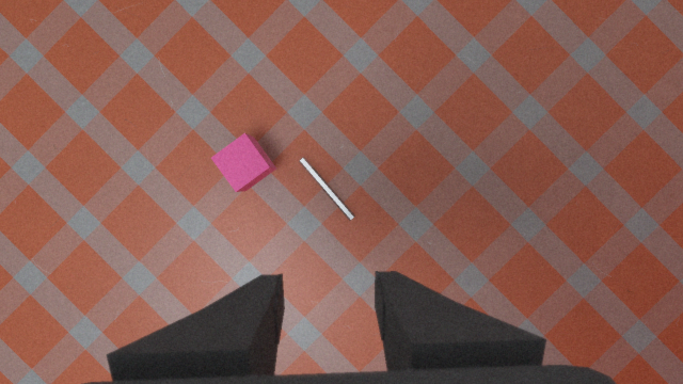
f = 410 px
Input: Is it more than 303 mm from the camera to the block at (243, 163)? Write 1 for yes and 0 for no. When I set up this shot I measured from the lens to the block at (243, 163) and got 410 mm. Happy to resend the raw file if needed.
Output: 1
